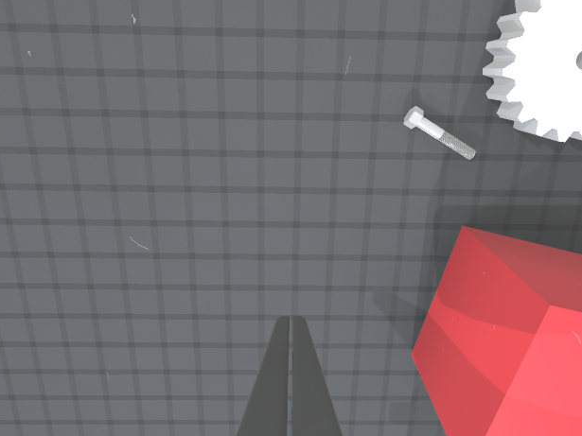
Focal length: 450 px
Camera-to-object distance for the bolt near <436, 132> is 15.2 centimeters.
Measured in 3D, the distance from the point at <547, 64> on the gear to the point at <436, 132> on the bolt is 3.7 centimeters.
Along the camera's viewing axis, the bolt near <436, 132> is 15.2 centimeters out.
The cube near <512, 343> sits 12.4 centimeters from the camera.
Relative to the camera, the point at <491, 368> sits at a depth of 13 centimeters.
